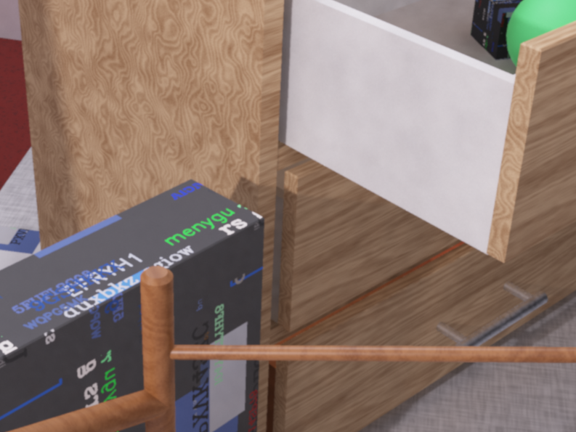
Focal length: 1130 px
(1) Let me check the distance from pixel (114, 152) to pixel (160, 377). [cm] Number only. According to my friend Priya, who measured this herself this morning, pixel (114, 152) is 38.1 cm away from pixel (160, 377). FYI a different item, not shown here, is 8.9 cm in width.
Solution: 38.1
